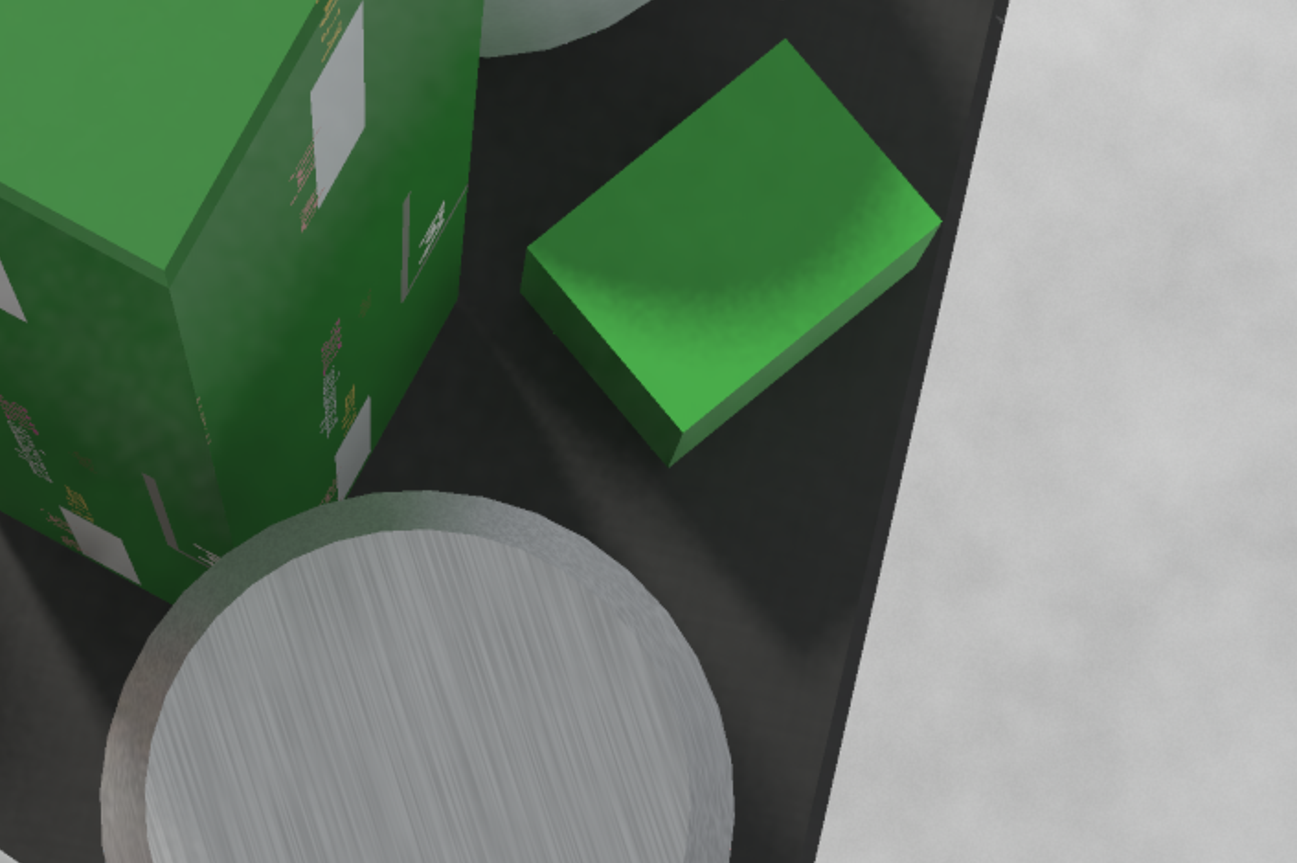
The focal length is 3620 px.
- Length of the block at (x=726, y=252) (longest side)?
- 0.042 m.
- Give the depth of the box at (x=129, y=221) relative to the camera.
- 0.249 m.
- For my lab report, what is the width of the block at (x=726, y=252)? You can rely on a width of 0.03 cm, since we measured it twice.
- Roughly 0.03 m. The 0.03 cm figure must have the wrong number or unit.
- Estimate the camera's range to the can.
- 0.298 m.
